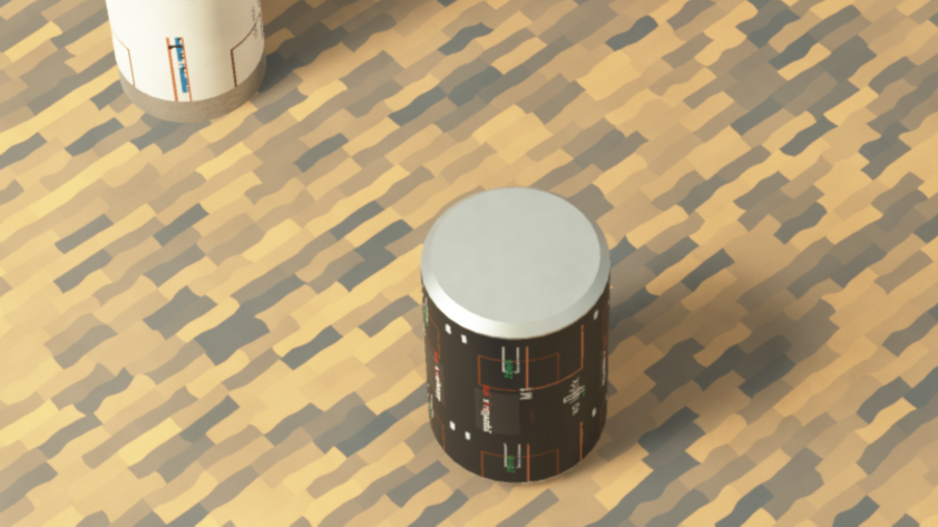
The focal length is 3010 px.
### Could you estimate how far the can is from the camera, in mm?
1146 millimetres

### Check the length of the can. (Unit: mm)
126 millimetres

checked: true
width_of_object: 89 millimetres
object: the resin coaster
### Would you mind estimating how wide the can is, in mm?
72 millimetres

